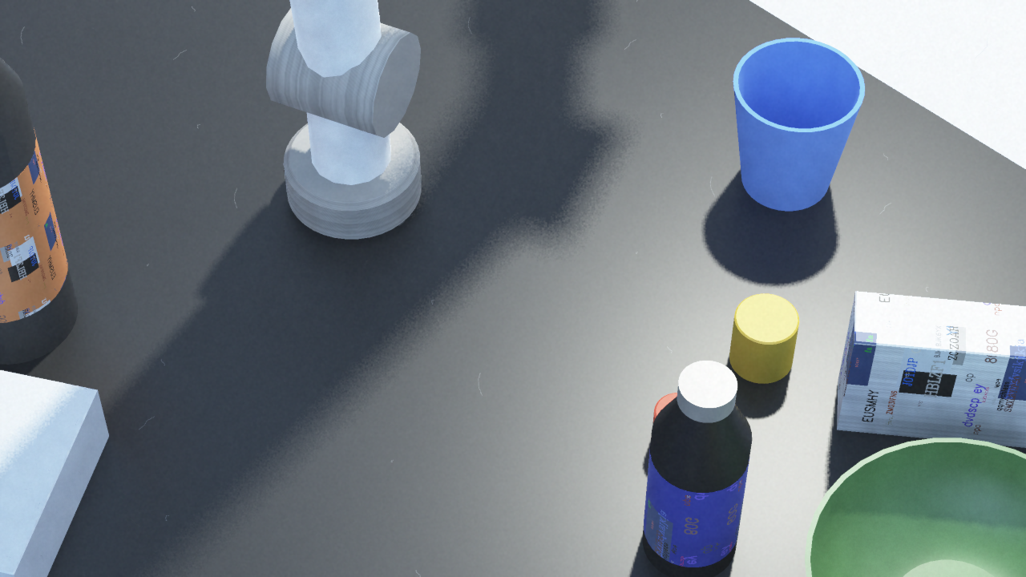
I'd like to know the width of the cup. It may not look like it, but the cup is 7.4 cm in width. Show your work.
Real size ≈ 7.4 cm (from the question)
Answer: 7.4 cm
